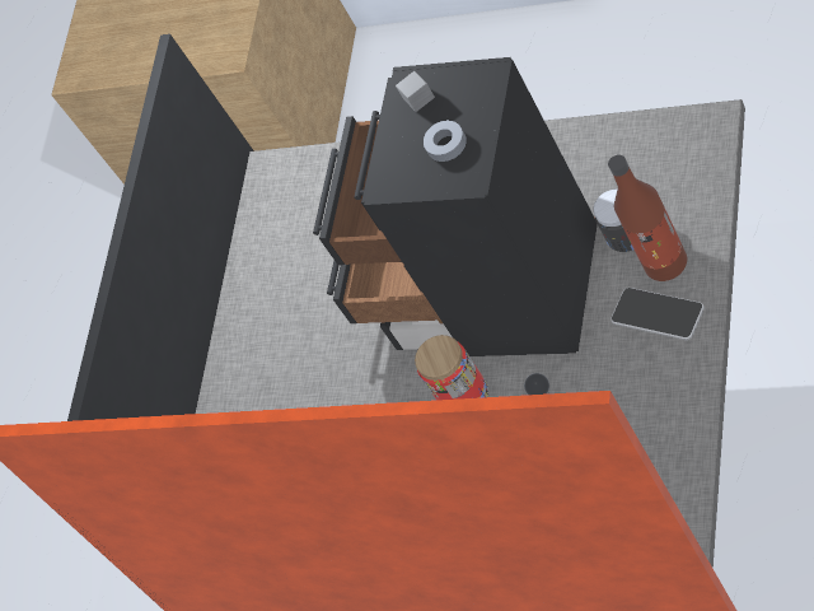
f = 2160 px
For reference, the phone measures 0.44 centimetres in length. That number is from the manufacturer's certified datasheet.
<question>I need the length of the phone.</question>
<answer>Roughly 14 centimetres. The 0.44 centimetres figure must have the wrong number or unit.</answer>
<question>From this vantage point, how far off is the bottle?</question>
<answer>Roughly 352 centimetres from the viewpoint.</answer>
